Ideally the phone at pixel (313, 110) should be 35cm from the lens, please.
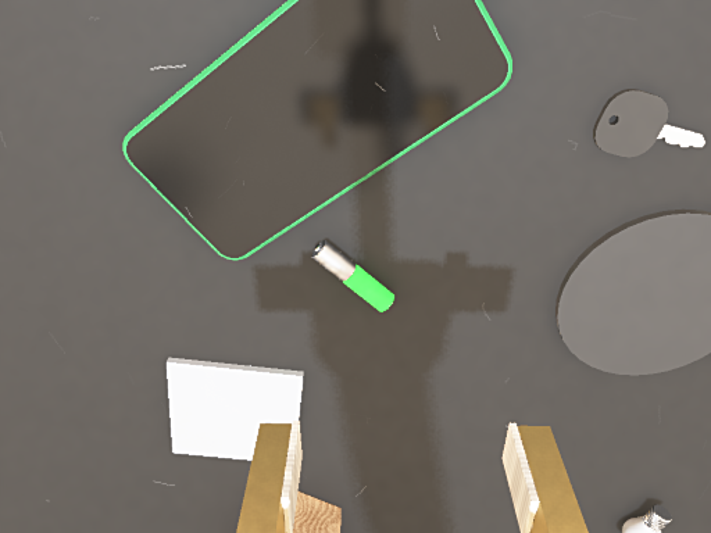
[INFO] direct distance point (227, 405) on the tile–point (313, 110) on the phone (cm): 17.5
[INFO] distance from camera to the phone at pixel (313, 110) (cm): 21.5
